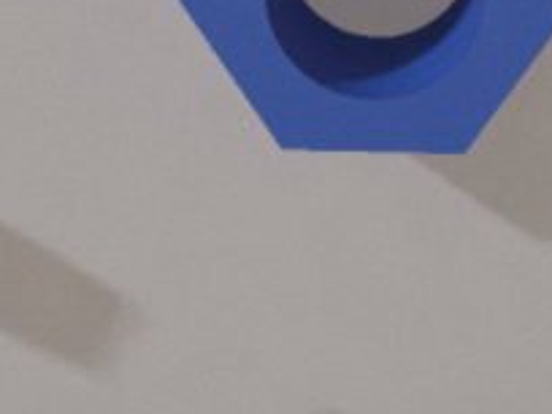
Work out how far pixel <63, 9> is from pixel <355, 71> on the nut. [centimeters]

Looks like 3.6 cm.

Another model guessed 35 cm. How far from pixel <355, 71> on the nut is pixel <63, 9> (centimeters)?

About 3.6 cm, straight-line.

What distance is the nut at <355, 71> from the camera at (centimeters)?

Its depth is about 9 cm.

